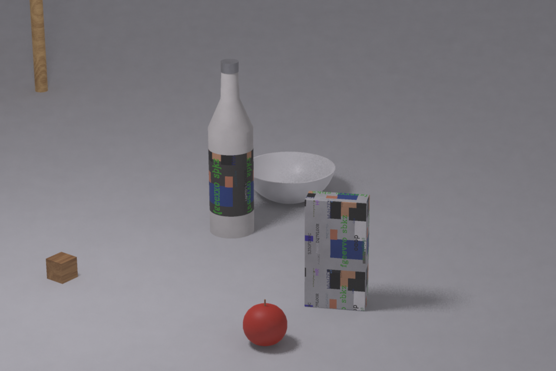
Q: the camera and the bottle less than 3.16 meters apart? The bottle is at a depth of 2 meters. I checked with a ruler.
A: Yes
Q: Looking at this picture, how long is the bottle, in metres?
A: 0.24
